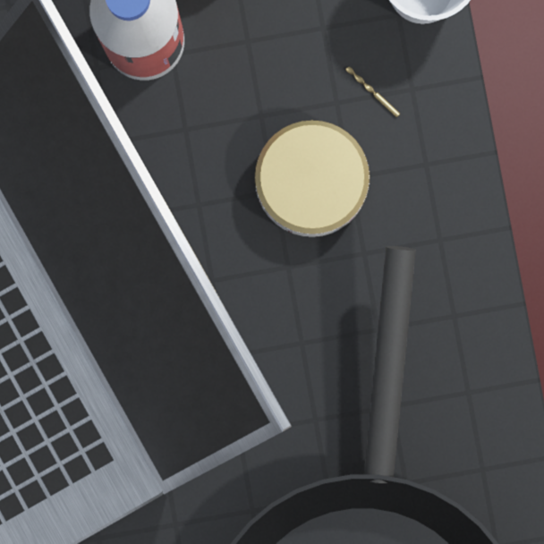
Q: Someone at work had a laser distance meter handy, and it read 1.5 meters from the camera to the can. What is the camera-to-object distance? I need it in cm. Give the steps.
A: Depth ≈ 150.0 cm (your figure)
No estimate is needed, so the answer is 150.0 cm.
